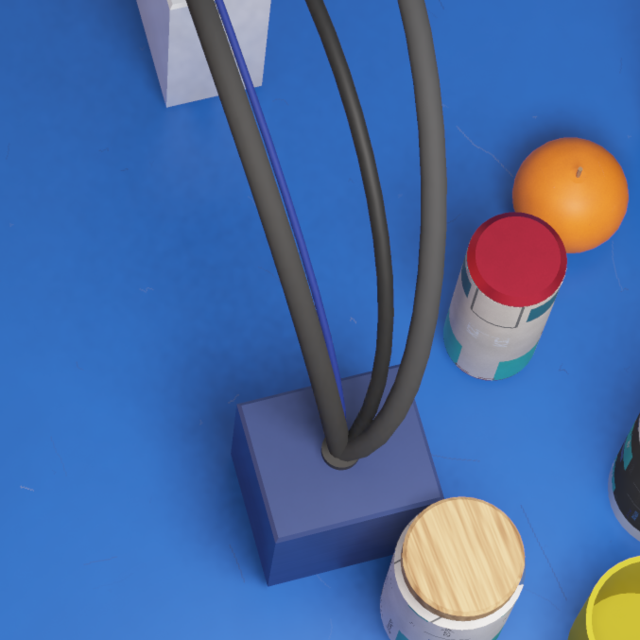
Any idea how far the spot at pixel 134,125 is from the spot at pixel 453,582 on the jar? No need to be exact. ~0.4 m
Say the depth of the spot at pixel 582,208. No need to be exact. Somewhere near 1.7 m.
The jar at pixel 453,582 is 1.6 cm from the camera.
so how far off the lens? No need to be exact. That 1.6 cm doesn't fit this picture. I'd estimate 1.6 m.
